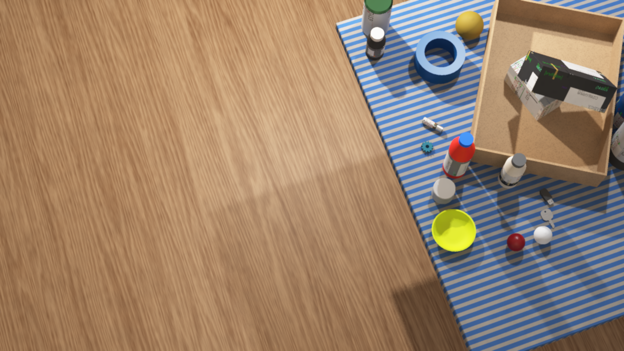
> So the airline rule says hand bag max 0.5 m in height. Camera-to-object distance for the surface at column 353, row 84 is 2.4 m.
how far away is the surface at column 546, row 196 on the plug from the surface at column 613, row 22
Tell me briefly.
I get 0.36 m.
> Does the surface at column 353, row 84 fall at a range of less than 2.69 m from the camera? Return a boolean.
True
